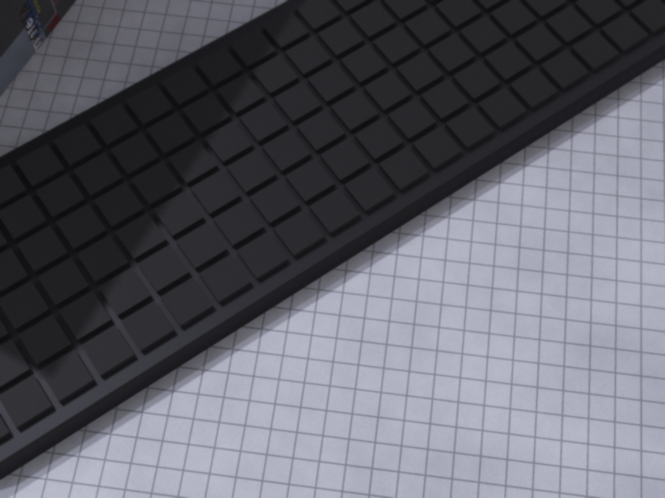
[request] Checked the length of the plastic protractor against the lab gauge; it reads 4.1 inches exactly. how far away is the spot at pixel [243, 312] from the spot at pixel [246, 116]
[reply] Roughly 3.8 inches
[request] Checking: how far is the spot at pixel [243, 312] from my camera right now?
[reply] Roughly 17.1 inches
